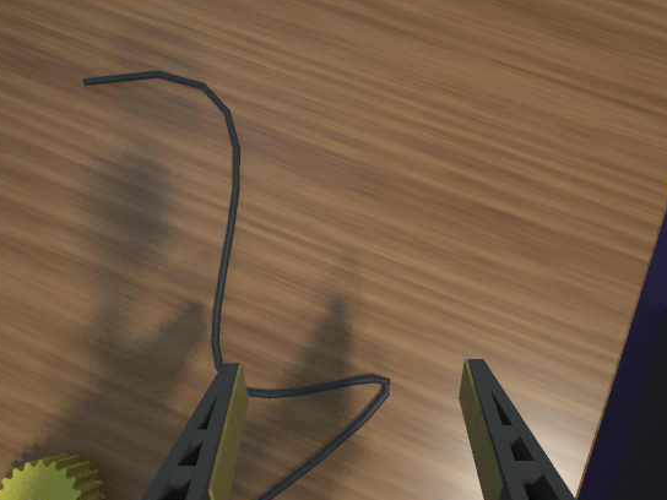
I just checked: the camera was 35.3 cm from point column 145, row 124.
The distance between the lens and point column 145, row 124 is 35.3 cm.
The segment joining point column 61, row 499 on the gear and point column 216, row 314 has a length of 12.9 cm.
